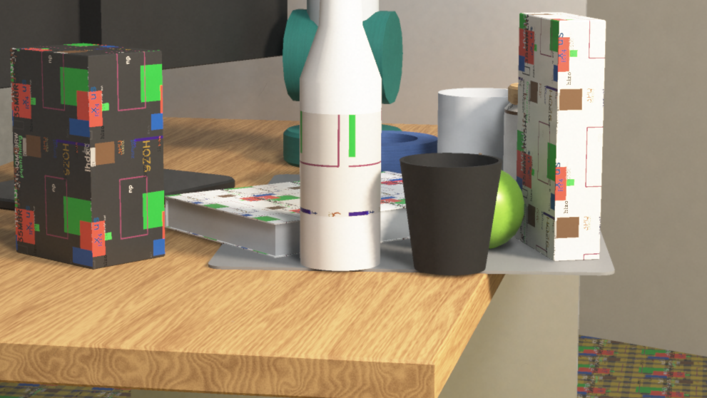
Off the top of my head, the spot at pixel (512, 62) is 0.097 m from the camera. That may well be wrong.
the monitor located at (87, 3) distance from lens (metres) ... 1.591
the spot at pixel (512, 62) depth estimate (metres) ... 2.147
